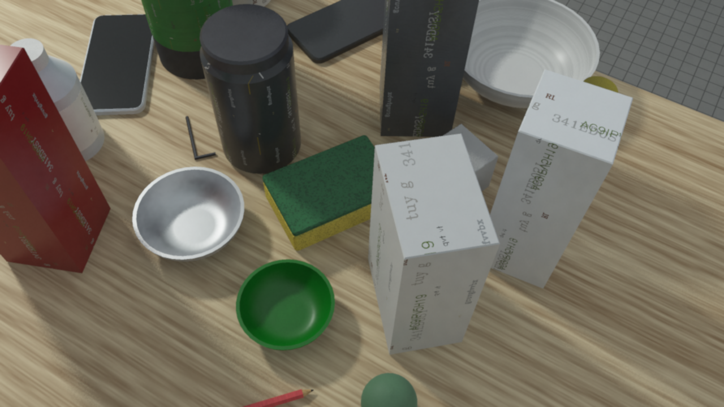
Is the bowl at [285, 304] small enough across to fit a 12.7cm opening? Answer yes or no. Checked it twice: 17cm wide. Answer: No
